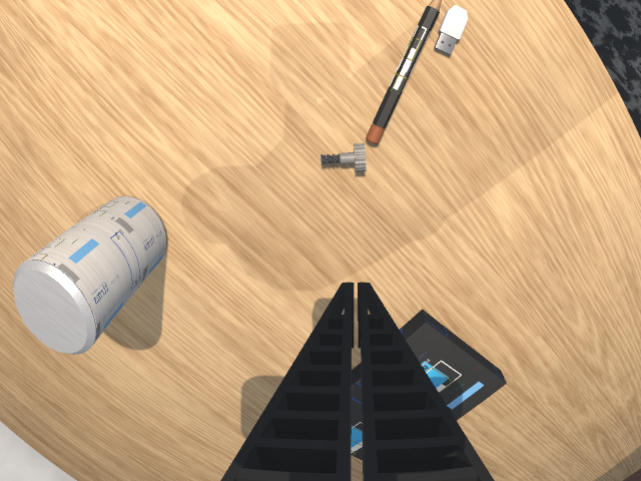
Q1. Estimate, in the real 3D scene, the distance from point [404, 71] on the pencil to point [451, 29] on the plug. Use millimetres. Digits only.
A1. 44

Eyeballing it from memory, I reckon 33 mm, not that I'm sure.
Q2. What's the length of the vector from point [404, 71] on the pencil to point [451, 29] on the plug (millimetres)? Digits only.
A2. 44

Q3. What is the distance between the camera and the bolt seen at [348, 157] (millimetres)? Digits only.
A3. 260

